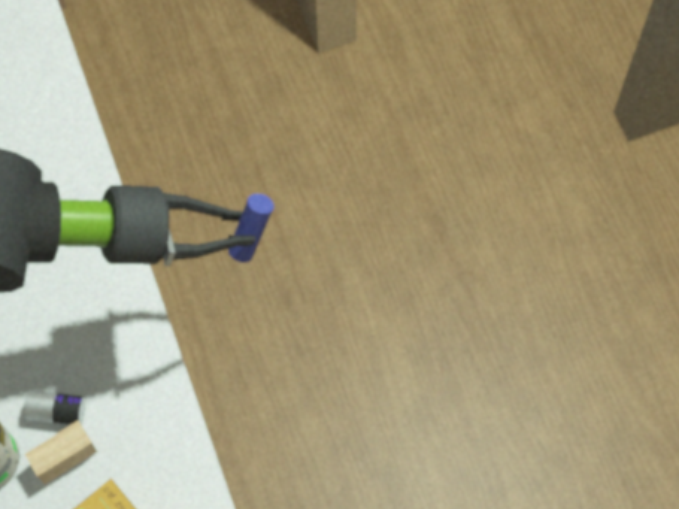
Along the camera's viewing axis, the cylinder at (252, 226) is 1.56 meters out.
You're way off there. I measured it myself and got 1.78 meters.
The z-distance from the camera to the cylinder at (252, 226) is 1.78 meters.
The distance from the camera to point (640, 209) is 3.18 meters.
